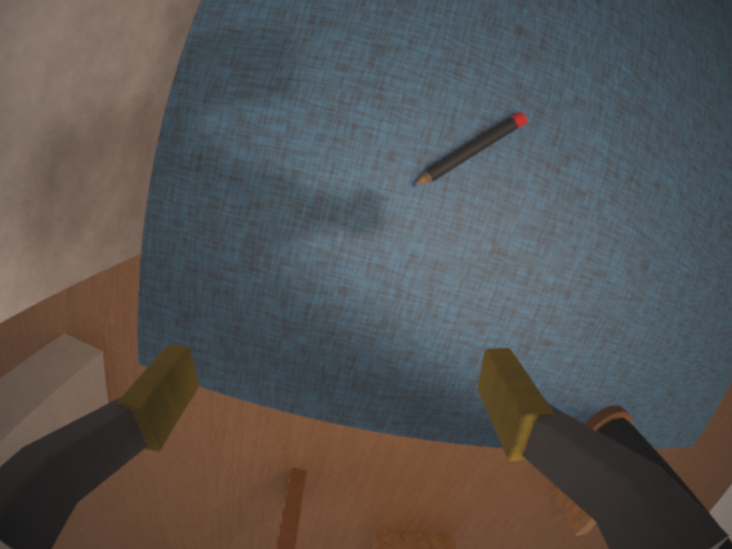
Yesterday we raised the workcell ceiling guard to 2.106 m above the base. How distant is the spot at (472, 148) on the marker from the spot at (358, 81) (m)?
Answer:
0.112
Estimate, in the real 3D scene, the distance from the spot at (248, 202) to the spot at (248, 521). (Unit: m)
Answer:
1.94
